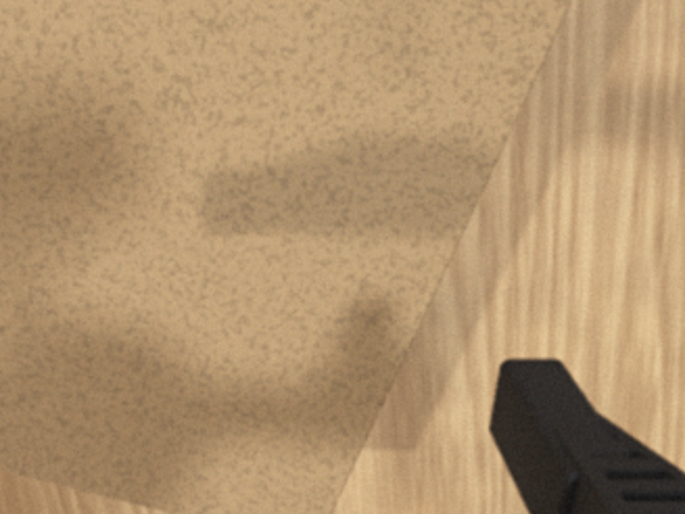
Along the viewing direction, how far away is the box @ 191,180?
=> 19.8 centimetres
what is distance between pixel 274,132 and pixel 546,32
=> 6.4 centimetres
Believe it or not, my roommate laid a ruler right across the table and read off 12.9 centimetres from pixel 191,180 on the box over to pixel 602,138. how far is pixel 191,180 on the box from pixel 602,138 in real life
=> 12.9 centimetres
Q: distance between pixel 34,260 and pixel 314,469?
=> 9.8 centimetres
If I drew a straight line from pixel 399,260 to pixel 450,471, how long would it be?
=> 12.1 centimetres
